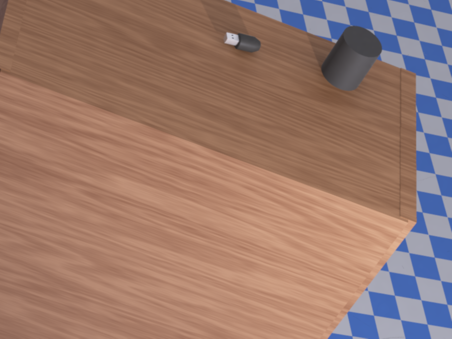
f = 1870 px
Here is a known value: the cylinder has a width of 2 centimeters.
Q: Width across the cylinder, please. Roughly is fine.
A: 2 centimeters
